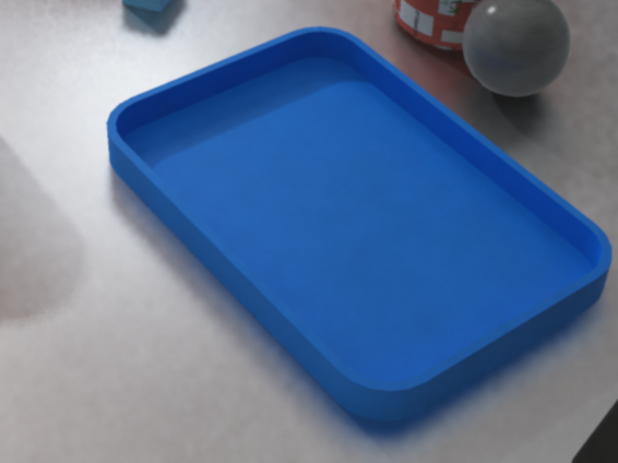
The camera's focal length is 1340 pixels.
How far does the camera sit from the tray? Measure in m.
0.746 m.
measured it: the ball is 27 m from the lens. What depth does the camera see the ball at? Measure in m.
I think there's been a mix-up: it looks like 0.793 m, not 27 m.
